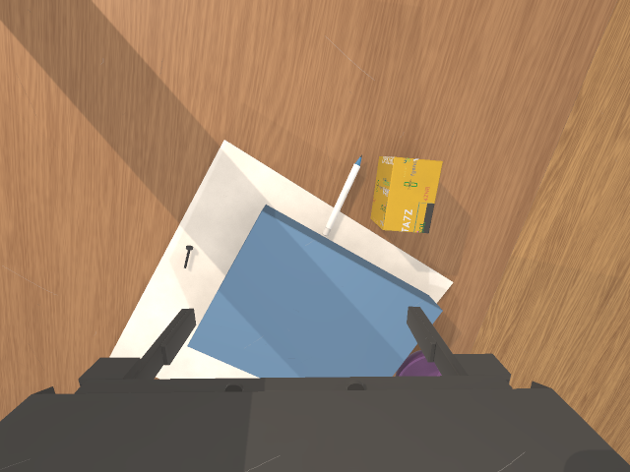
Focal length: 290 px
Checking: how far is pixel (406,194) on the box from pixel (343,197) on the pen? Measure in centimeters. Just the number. 6.8
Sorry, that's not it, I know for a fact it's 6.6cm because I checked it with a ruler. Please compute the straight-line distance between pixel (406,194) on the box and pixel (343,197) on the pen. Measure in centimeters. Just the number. 6.6
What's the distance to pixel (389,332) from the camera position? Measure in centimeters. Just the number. 31.3
